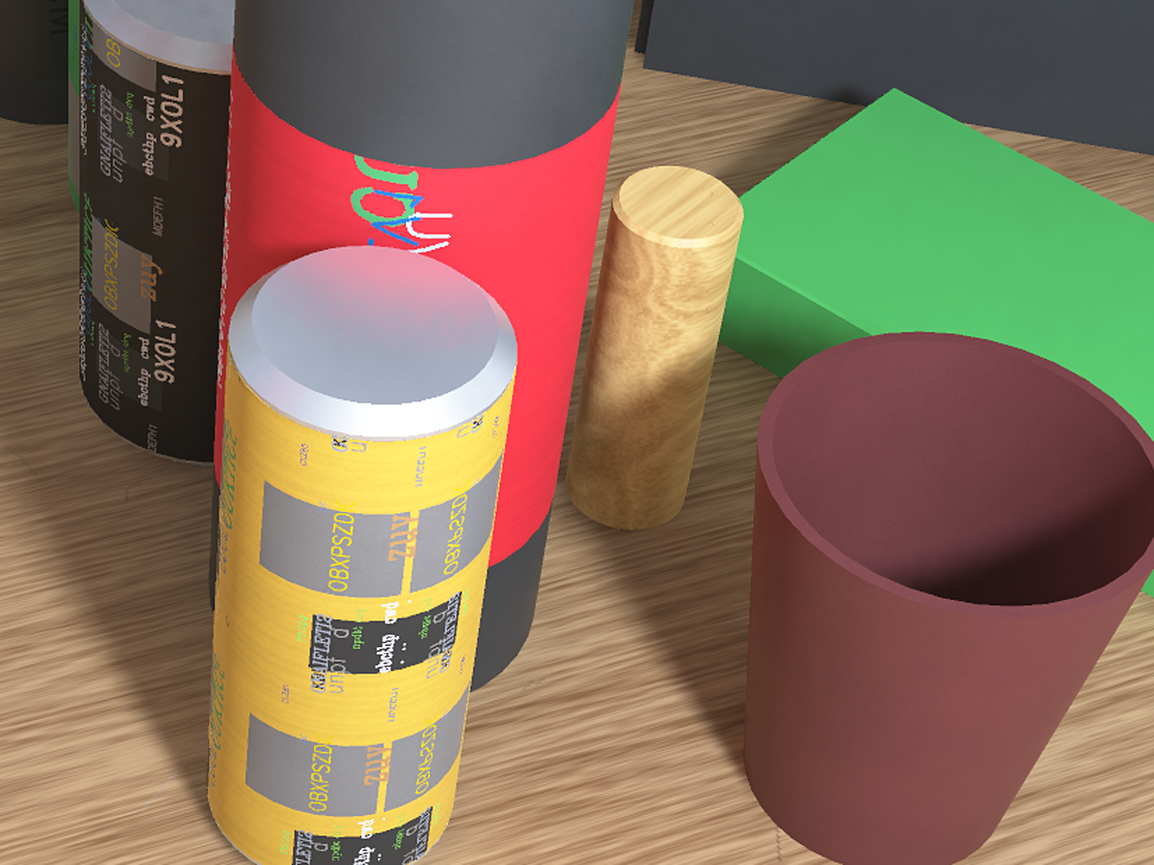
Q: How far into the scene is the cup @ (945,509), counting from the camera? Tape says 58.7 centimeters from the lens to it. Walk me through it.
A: Depth = 58.7 cm (from the question)
Answer: 58.7 cm
